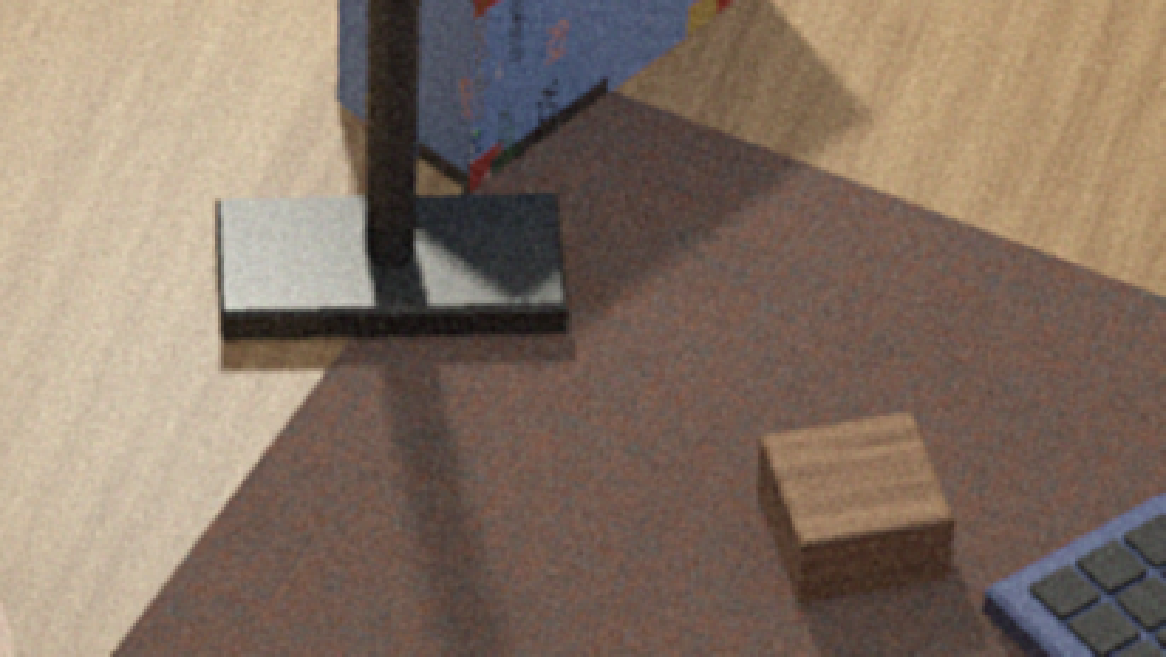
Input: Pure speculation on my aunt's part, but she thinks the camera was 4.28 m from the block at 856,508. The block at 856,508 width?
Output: 0.06 m.
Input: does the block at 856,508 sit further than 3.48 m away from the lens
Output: No.
